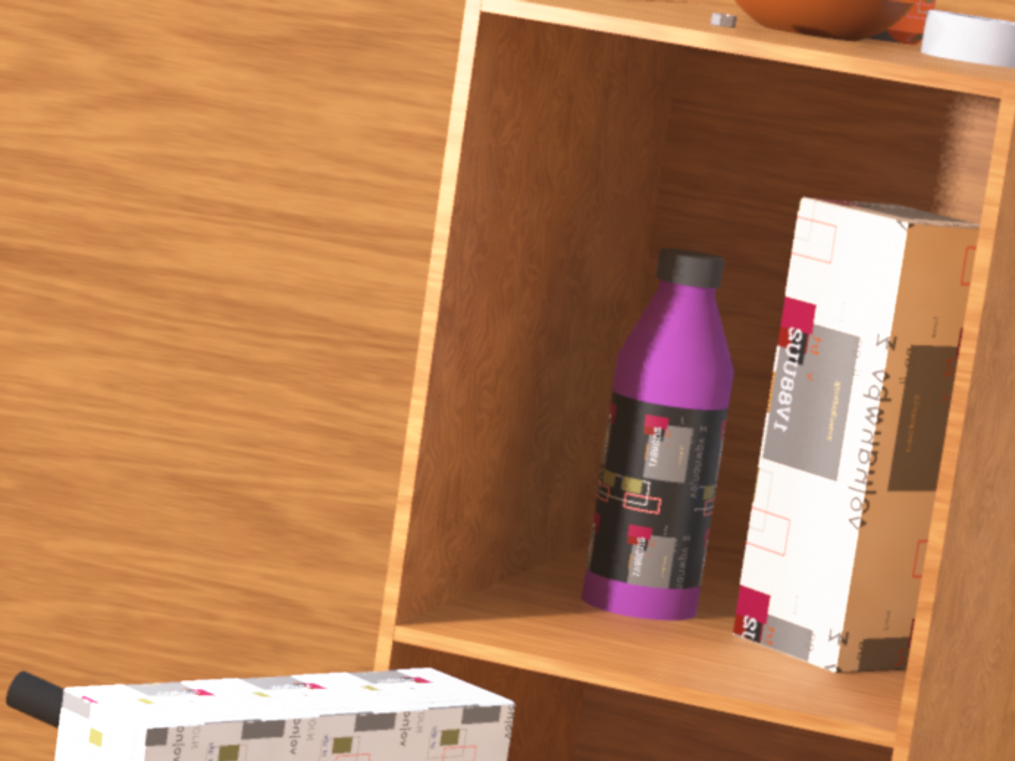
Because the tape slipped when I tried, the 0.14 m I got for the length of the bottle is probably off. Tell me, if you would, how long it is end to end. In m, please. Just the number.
0.17
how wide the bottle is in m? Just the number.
0.05
